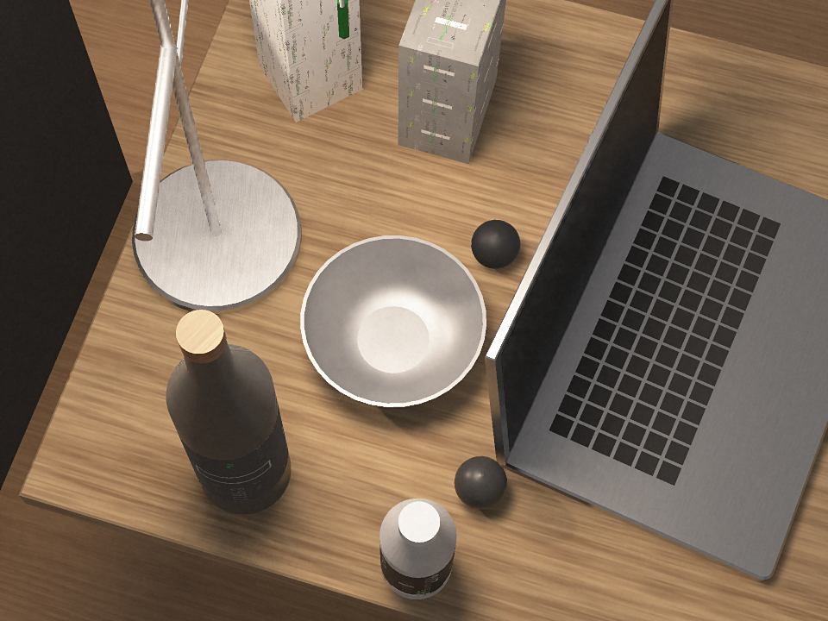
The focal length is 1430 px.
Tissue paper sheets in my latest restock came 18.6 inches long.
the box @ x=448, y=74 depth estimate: 45.9 inches
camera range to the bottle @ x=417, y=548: 40.8 inches
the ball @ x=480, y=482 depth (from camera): 44.5 inches
